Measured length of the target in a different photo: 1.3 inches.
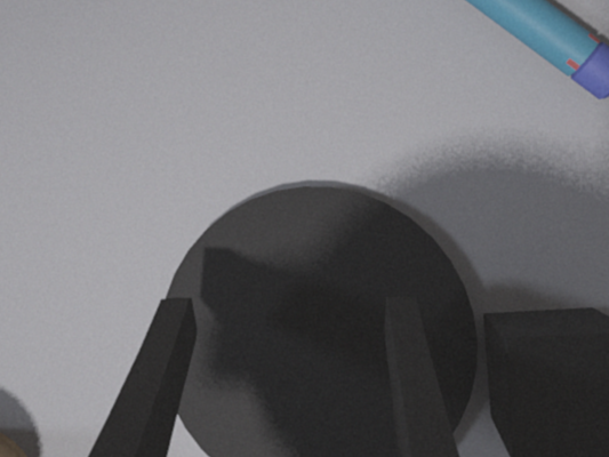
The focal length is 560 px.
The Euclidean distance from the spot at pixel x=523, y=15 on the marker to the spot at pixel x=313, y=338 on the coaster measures 4 inches.
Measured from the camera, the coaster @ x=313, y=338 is 6 inches away.
